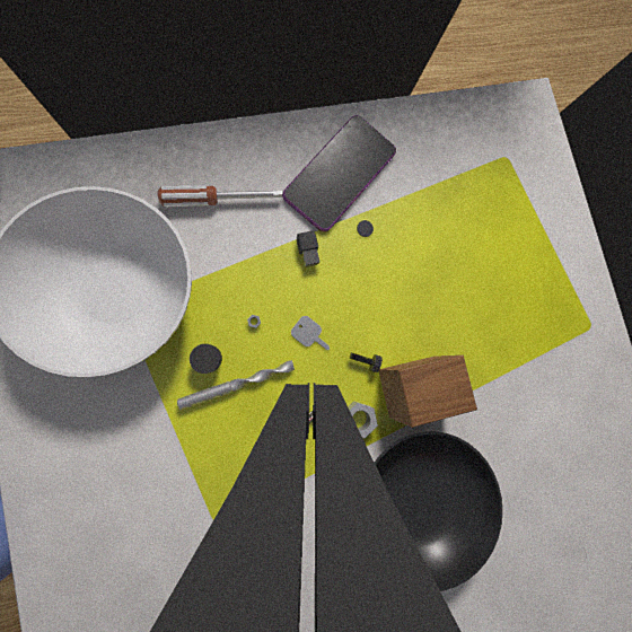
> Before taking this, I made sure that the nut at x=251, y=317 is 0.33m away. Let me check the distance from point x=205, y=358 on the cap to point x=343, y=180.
roughly 0.206m
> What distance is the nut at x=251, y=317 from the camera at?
0.33m
